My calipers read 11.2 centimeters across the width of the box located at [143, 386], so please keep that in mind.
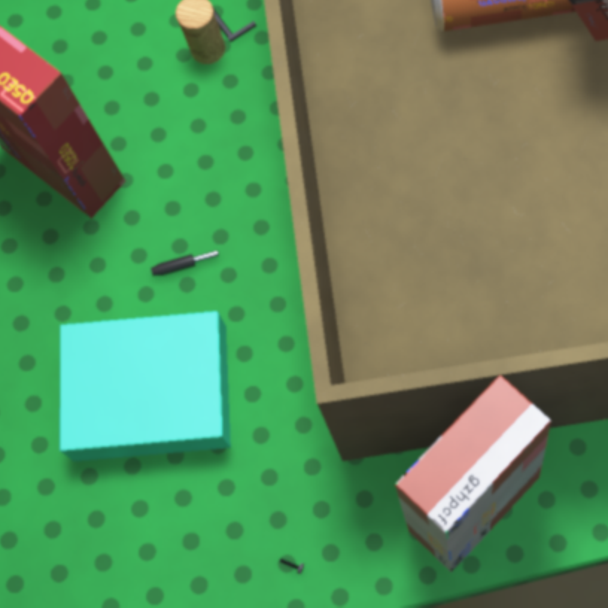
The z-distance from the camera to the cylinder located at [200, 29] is 107.3 centimeters.
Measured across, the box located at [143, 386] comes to 11.2 centimeters.
